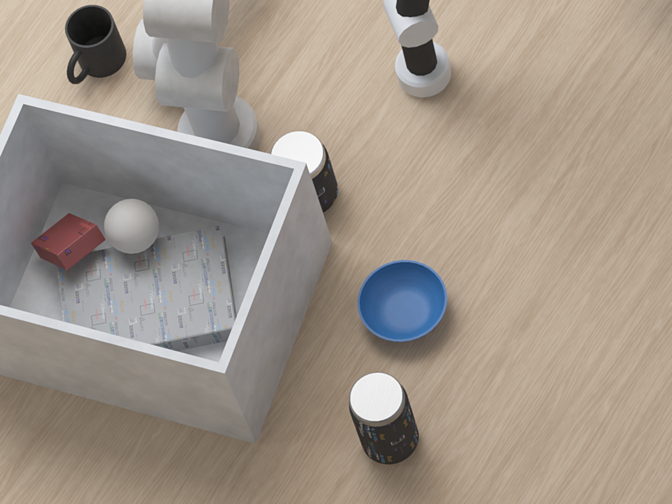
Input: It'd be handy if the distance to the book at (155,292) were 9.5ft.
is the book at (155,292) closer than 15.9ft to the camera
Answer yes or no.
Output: Yes.
